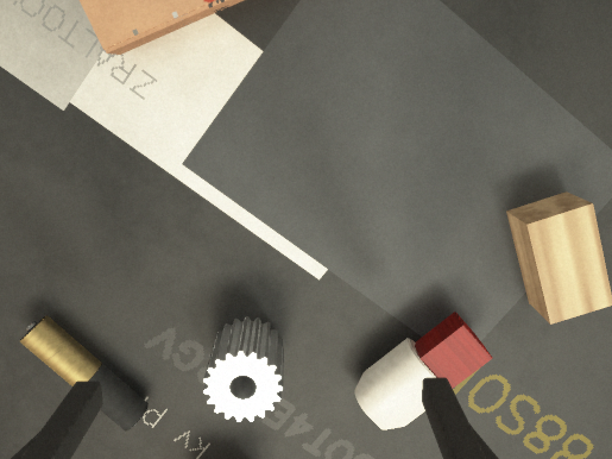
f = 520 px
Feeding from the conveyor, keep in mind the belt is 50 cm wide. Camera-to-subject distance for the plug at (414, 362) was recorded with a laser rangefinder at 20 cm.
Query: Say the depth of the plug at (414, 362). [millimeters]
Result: 200
